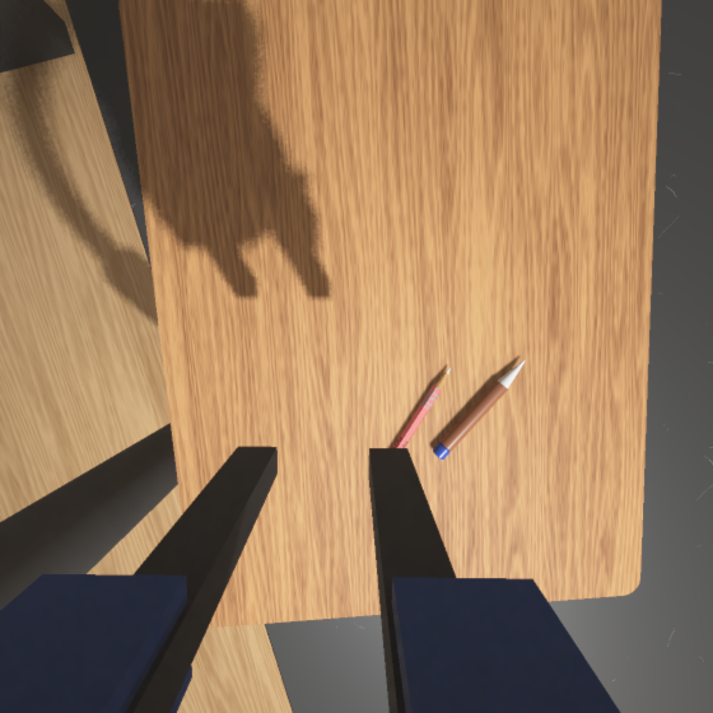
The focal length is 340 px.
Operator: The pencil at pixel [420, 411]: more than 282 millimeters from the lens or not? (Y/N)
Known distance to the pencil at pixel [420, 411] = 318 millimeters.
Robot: Y
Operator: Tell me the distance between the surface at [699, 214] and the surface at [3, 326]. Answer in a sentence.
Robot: I get 2054 millimeters.
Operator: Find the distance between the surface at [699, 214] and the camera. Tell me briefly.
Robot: 315 millimeters from the camera.
